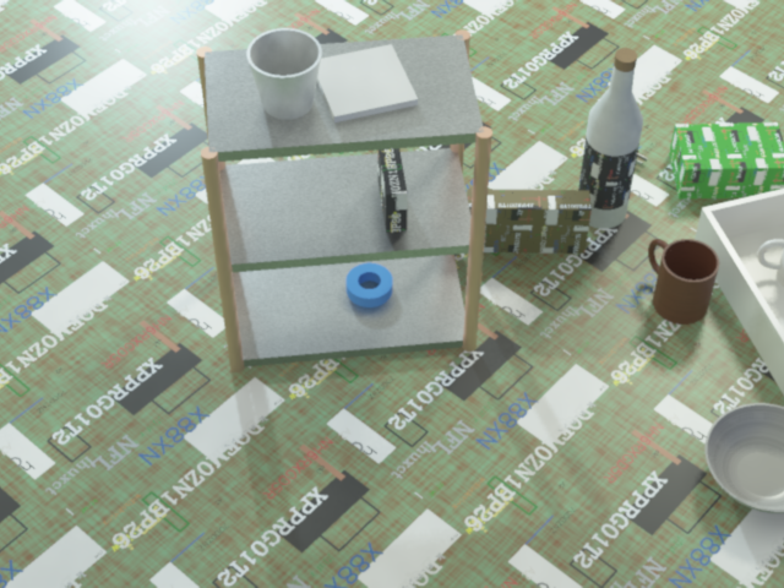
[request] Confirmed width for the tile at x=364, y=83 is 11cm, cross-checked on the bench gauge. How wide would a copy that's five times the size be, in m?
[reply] 0.55 meters.
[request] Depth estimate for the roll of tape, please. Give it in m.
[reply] About 2.18 meters.
